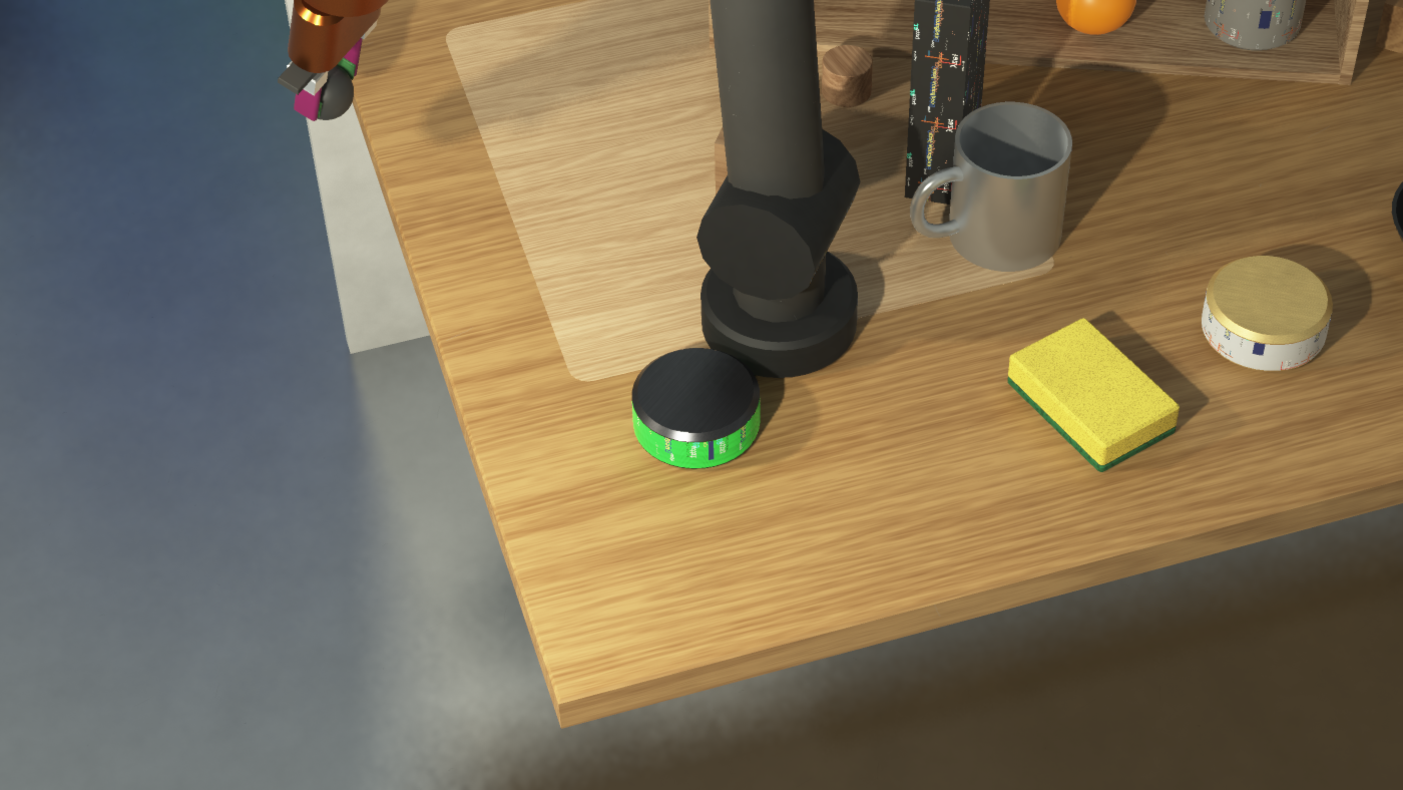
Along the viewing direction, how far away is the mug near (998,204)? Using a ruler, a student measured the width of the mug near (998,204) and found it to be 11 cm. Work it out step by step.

Physical size ≈ 11.0 cm (your figure)
Edge pixels: (954, 155), (1063, 217)
Apparent size = √((1063 − 954)² + (217 − 155)²) = 125 px
Focal length ≈ 2490 px
Depth = focal length × physical size ÷ apparent size = 2490 × 11.0 ÷ 125 = 219.1 cm
